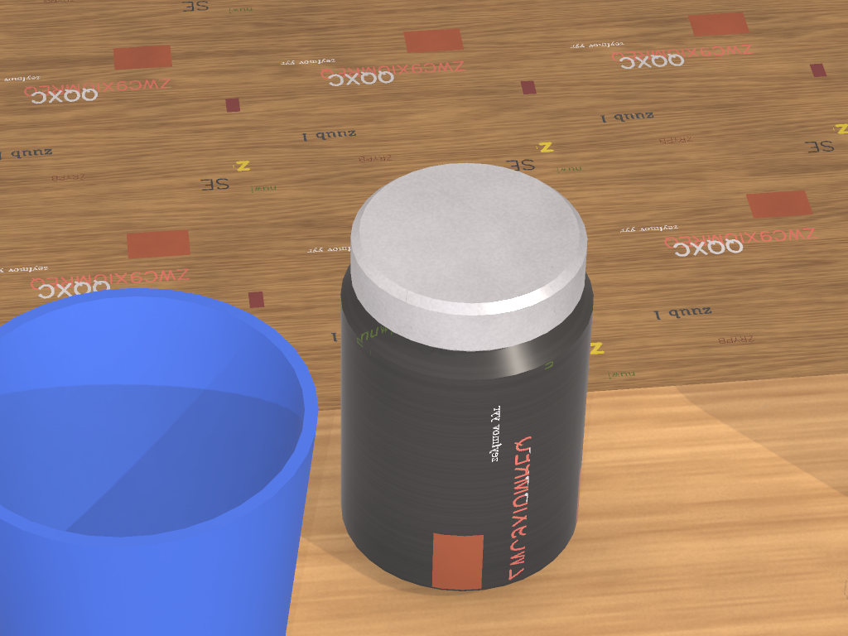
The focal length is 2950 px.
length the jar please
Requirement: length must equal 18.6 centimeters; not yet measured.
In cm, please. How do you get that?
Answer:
Depth: about 73.1 cm
Edge pixels: (467, 163), (467, 590)
Apparent span = 590 - 163 = 427 px
Physical span = depth * apparent span / focal length = 73.1 * 427 / 2950 = 10.6 cm
